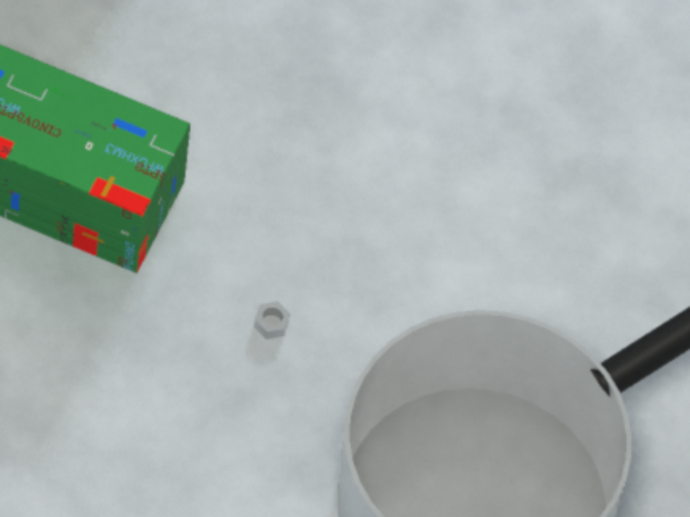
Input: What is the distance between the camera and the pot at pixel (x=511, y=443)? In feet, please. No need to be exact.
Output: Somewhere near 13 ft.
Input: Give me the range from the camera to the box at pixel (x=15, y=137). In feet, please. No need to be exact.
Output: 13 ft from the camera.
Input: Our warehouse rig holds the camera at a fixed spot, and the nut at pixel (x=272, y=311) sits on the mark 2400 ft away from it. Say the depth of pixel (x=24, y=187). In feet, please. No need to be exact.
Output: Close to 13 ft.
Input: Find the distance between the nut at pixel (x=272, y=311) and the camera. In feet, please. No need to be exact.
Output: It looks closer to 13 ft, so I'd double-check that 2400 ft.
